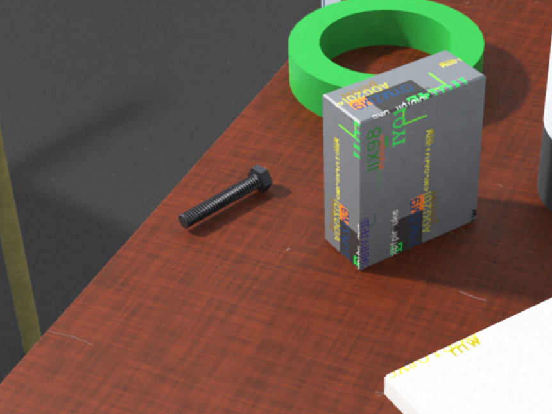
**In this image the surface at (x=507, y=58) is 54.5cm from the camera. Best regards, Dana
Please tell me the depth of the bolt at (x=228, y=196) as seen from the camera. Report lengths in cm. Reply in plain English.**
The depth is 46.2cm.

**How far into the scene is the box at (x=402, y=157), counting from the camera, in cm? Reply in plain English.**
That's 41.7cm.

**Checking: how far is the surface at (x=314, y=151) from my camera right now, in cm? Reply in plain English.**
49.3cm from the camera.

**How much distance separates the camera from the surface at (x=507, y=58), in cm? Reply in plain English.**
54.5cm.

